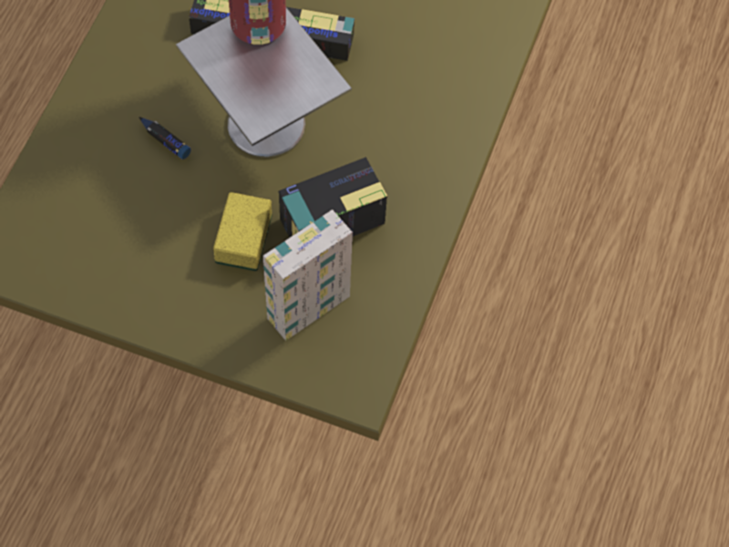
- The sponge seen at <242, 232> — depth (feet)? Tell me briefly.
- Somewhere near 6.4 feet.
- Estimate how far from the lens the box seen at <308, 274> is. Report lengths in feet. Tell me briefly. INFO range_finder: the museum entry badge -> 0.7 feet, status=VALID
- Roughly 5.9 feet from the viewpoint.
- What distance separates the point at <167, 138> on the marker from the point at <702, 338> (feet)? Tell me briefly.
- About 4.3 feet.
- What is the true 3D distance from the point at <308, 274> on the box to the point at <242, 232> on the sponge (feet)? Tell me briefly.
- That's roughly 0.6 feet.
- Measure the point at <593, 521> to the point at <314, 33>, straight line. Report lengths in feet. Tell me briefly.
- approx 3.7 feet
